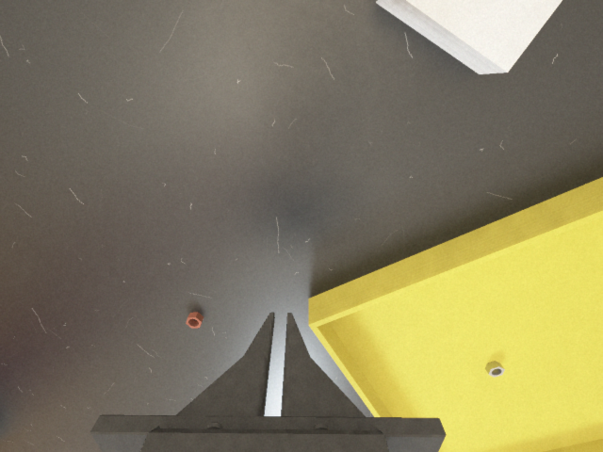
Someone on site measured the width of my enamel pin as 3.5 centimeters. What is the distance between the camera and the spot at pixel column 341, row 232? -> 16.5 centimeters
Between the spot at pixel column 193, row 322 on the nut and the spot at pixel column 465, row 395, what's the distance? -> 21.3 centimeters
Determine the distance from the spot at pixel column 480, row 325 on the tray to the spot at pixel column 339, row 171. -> 14.2 centimeters
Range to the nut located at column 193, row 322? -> 19.7 centimeters
